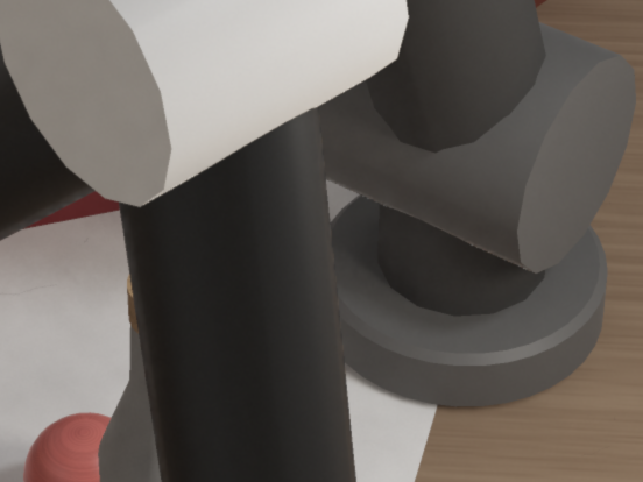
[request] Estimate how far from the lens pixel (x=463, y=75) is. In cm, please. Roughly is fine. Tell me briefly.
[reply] Looks like 121 centimeters.
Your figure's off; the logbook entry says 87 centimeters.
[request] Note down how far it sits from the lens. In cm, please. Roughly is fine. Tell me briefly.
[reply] You said it's 87 centimeters.
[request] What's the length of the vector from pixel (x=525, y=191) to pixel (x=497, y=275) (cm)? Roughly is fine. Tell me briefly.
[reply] 6 centimeters
